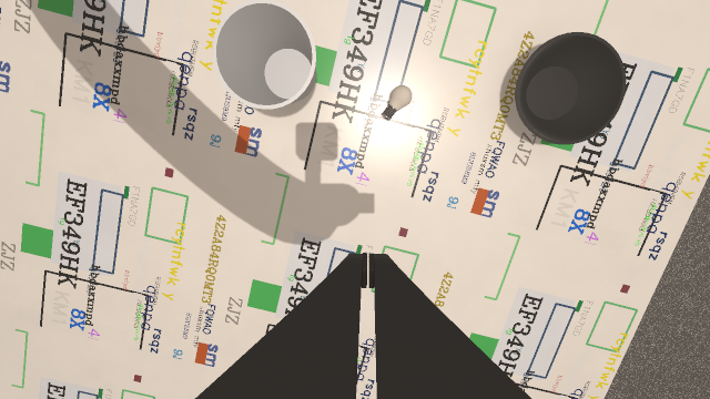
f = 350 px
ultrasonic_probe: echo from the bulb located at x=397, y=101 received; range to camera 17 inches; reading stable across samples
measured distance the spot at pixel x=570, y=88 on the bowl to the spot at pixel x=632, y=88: 3.2 inches
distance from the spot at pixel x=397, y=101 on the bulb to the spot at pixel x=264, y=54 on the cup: 6.7 inches
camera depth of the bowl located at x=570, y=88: 17.5 inches
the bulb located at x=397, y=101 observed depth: 17 inches
